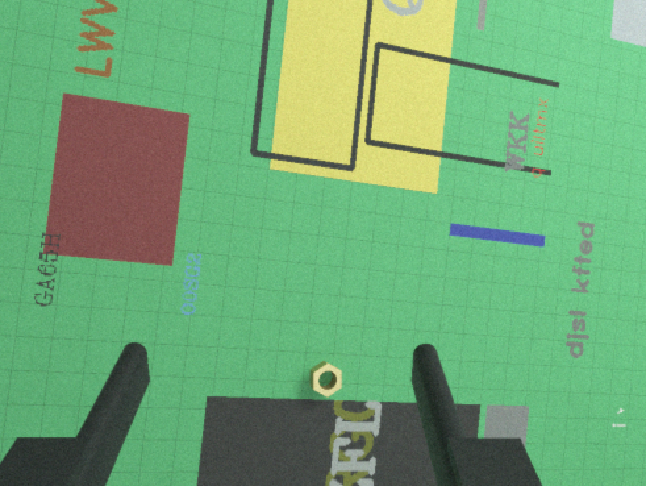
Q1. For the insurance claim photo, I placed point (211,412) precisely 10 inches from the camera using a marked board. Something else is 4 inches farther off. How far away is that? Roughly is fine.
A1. 14 inches.

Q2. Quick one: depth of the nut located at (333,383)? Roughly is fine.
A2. 10 inches.

